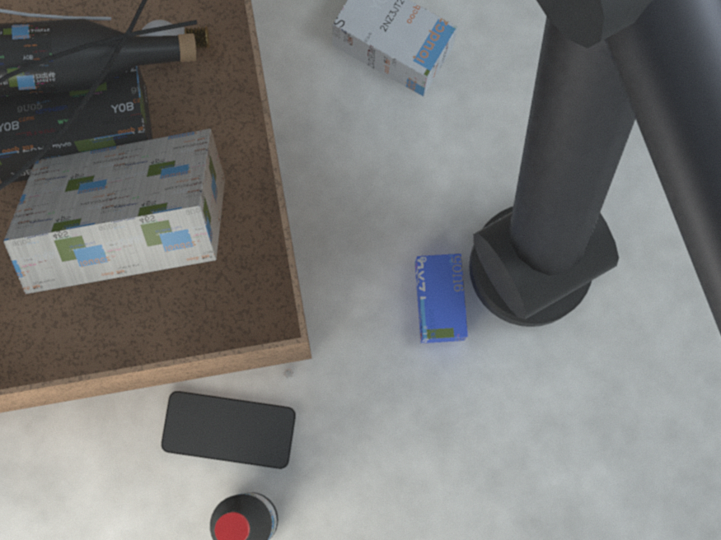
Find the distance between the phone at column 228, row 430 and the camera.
1.293 metres
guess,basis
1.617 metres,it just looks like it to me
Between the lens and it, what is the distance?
1.293 metres
